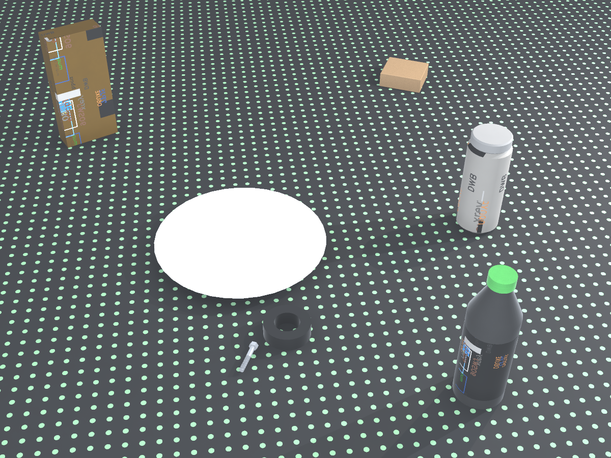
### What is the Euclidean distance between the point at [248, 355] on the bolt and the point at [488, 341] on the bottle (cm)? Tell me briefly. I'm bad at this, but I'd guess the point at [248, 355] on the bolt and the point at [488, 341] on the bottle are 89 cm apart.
28.9 cm

